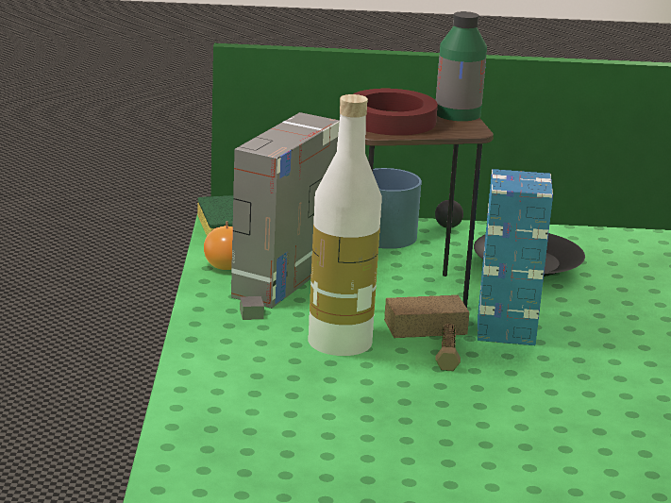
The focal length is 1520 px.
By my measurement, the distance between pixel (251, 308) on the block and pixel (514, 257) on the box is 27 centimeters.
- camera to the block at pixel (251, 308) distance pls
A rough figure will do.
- 154 centimeters
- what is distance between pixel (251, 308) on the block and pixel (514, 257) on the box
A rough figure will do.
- 27 centimeters
